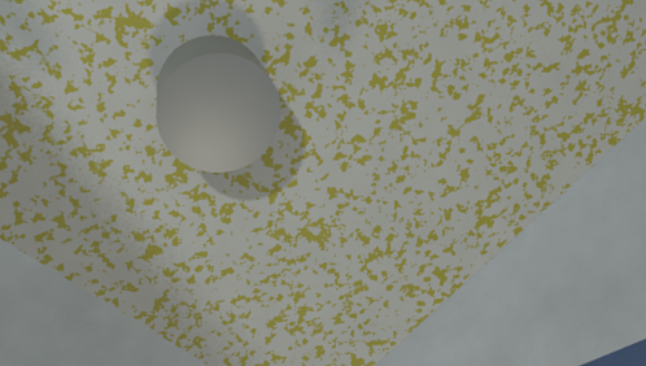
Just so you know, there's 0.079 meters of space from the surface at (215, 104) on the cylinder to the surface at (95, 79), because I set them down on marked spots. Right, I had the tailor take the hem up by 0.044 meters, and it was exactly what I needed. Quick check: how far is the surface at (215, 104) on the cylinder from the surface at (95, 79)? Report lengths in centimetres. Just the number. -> 7.9
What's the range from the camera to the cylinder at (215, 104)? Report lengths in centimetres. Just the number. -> 29.8
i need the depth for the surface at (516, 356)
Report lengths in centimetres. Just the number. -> 49.1
